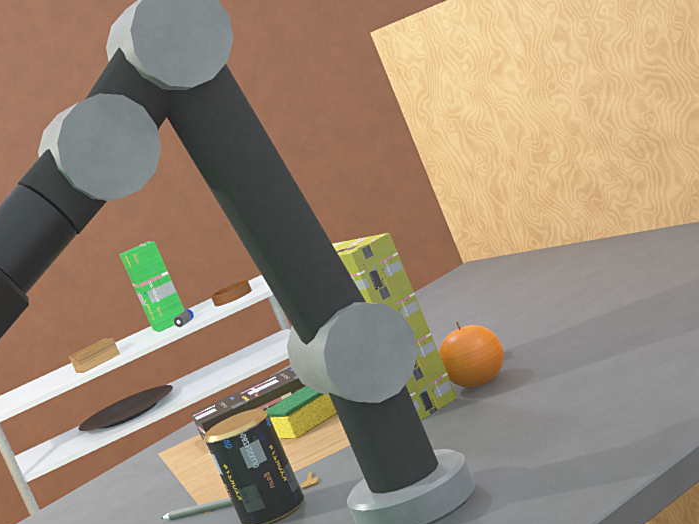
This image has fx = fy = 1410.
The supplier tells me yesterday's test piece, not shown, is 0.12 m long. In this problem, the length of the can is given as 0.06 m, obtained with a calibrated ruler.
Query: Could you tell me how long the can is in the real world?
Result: From what you told me, 0.06 m.
